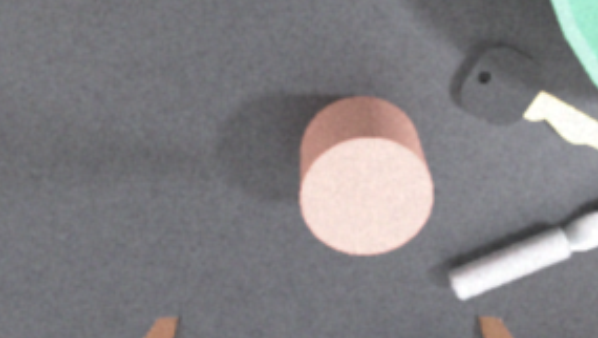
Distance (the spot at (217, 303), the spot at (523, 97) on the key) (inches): 5
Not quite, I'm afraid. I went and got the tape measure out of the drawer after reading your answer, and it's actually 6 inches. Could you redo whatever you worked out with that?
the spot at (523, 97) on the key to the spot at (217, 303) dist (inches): 6
